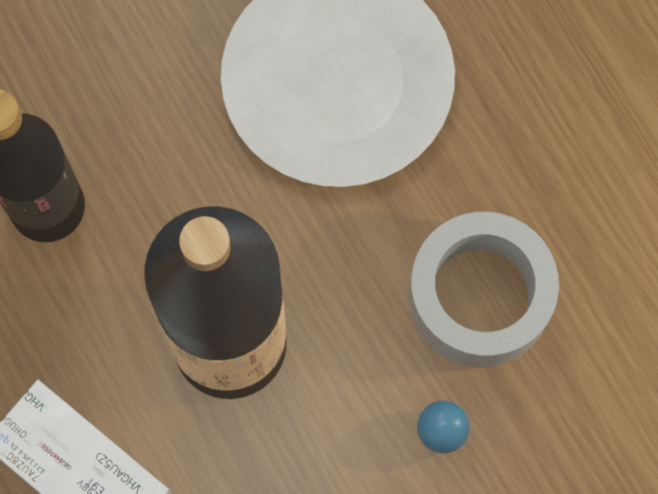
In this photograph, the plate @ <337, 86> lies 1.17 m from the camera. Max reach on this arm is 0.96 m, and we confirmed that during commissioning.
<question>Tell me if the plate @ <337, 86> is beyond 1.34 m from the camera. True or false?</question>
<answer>False.</answer>
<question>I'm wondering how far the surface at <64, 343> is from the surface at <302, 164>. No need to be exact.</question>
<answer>0.19 m.</answer>
